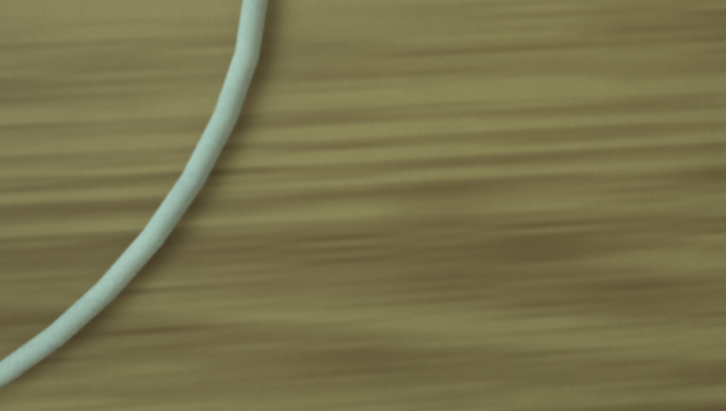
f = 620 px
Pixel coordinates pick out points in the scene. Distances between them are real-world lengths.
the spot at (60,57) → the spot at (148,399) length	6.9 centimeters
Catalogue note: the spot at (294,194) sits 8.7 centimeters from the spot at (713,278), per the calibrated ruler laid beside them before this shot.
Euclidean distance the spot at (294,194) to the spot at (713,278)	8.7 centimeters
